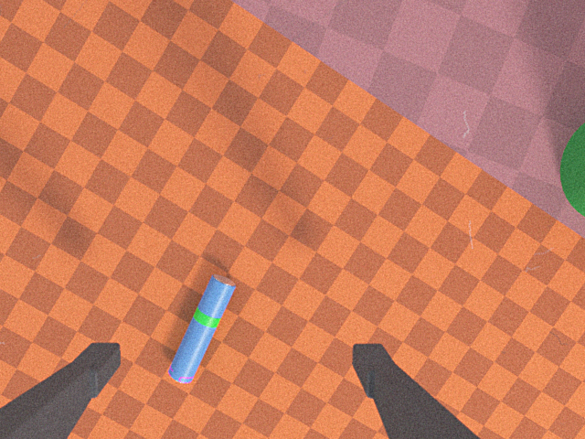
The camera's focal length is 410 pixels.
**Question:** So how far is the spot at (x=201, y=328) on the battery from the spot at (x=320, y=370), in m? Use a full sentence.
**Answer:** The distance from the spot at (x=201, y=328) on the battery to the spot at (x=320, y=370) is 0.055 metres.

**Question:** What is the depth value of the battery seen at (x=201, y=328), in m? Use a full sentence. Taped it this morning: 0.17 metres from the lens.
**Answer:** The range from the camera to the battery seen at (x=201, y=328) is 0.17 metres.

